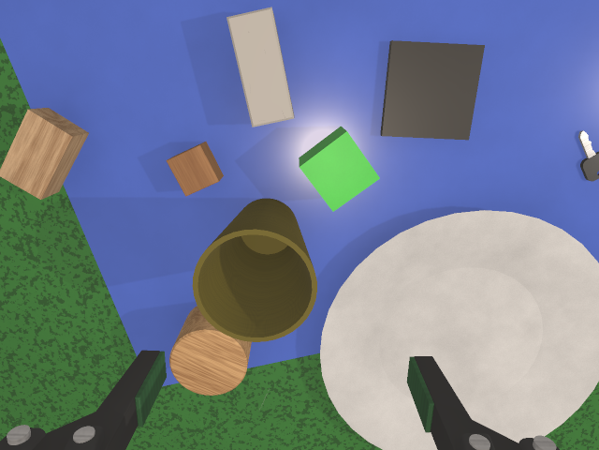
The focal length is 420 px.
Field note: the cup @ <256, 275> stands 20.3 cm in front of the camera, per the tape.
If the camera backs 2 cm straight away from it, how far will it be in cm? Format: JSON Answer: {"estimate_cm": 22.3}
